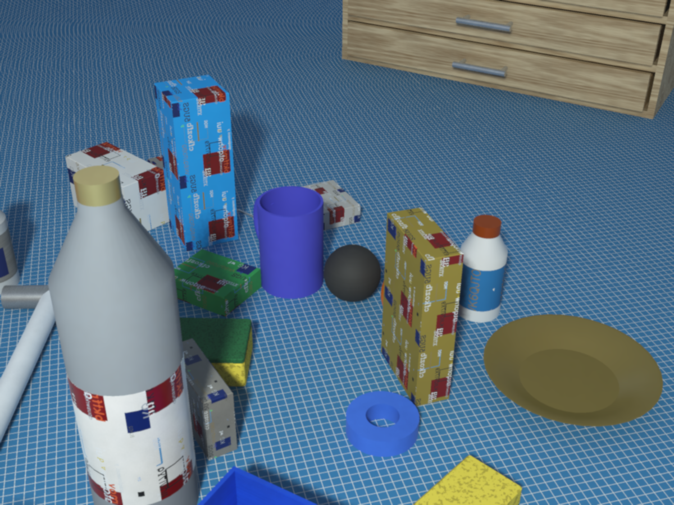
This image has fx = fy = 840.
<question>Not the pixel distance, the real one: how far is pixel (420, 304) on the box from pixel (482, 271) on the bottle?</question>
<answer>0.169 m</answer>
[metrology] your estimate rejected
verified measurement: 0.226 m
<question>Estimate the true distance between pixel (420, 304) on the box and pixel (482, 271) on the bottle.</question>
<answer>0.226 m</answer>
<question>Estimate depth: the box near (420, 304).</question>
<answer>1.021 m</answer>
